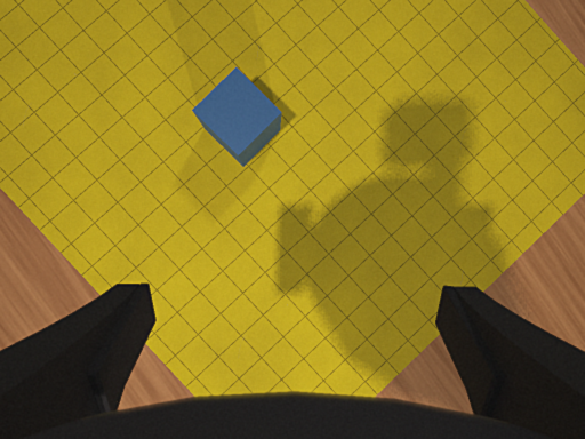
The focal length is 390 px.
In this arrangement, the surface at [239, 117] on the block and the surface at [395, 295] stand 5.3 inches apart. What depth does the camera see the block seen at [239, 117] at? 7.5 inches.
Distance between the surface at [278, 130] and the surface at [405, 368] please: 6.2 inches.
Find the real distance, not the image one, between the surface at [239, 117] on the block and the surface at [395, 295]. 5.3 inches.
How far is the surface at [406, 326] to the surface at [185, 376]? 5.2 inches.
